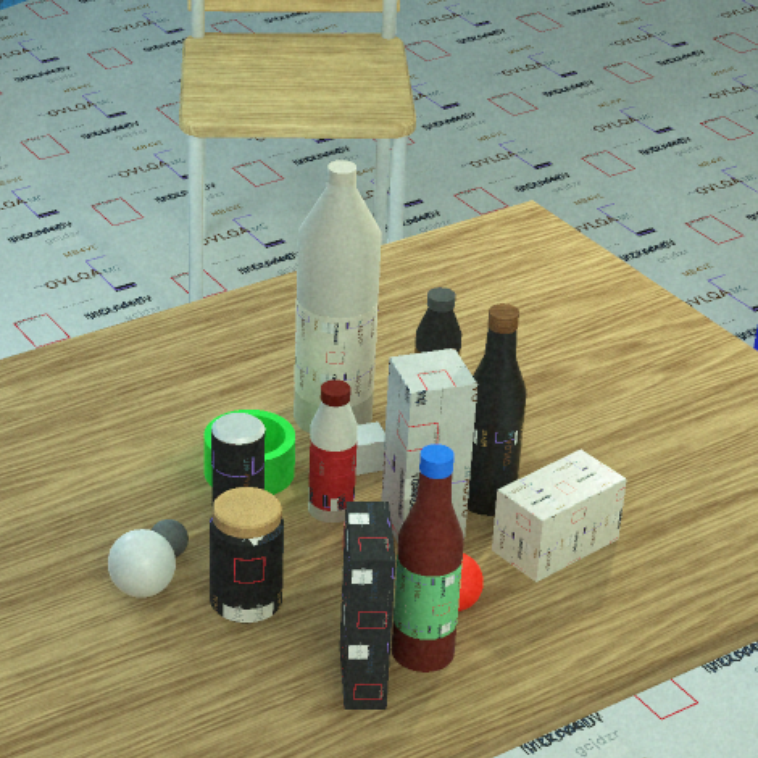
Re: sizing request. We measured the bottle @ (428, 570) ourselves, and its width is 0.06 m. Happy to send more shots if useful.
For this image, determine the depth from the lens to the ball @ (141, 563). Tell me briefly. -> The depth at the ball @ (141, 563) is 2.01 m.
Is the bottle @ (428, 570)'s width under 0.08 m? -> yes
